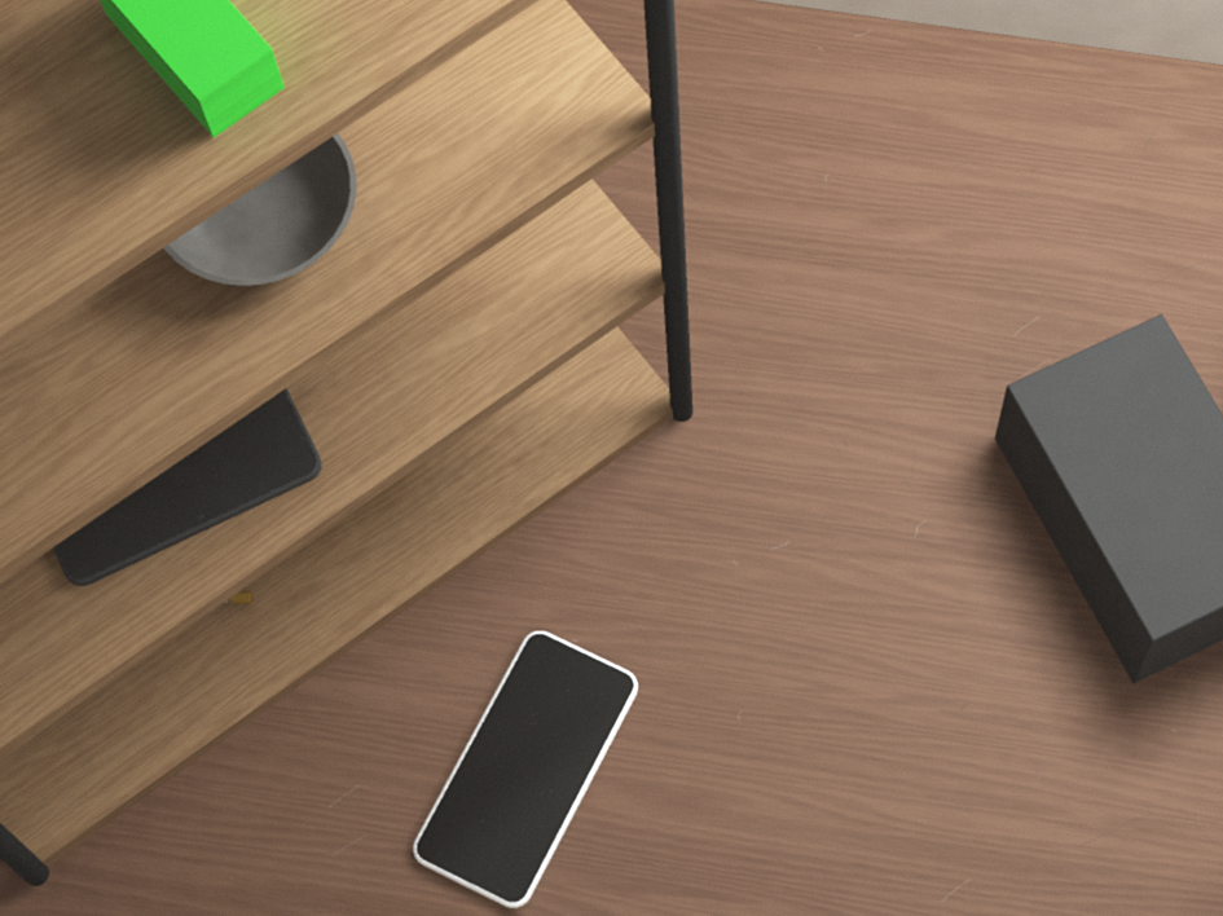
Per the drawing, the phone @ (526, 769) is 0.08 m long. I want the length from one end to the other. 0.08 m
